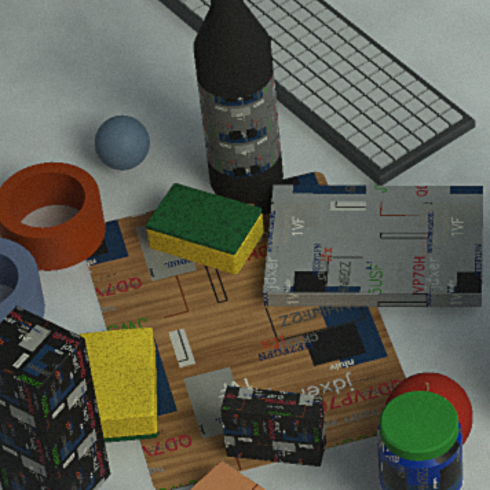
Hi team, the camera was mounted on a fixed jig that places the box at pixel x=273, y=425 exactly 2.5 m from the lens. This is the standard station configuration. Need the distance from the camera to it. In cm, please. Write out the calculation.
Depth = 250.0 cm (given)
No estimate is needed, so the answer is 250.0 cm.
